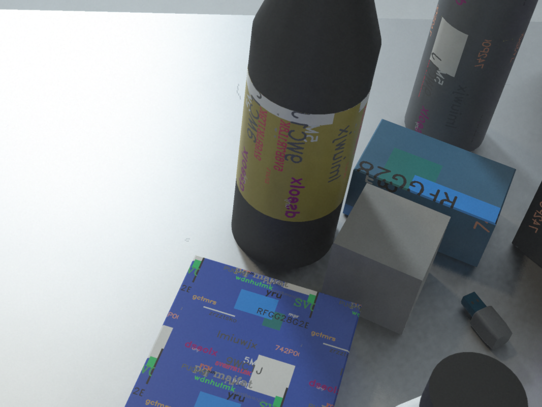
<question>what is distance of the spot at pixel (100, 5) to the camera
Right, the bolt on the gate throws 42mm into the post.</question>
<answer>2164mm</answer>
